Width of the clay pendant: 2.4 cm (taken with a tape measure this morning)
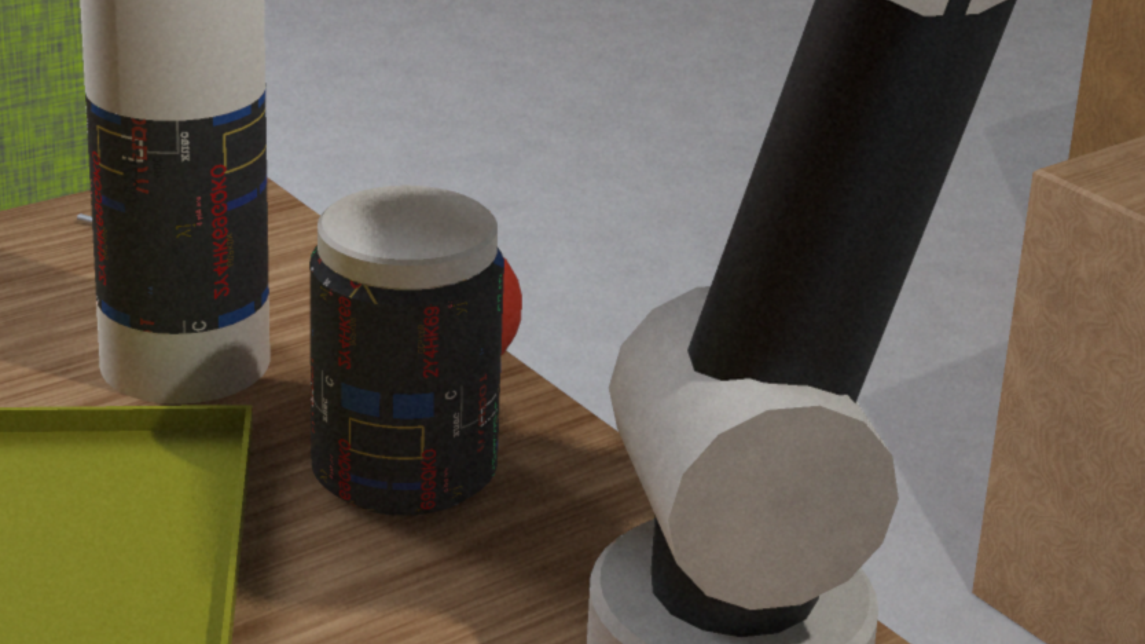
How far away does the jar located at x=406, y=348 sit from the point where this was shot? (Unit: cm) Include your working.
Real size ≈ 8.6 cm
Opposite edges: (311, 350), (501, 350)
Size in pixels = 501 − 311 = 190 px
Focal length ≈ 2000 px
Depth = focal length × real size / size in pixels = 2000 × 8.6 / 190 = 90.5 cm
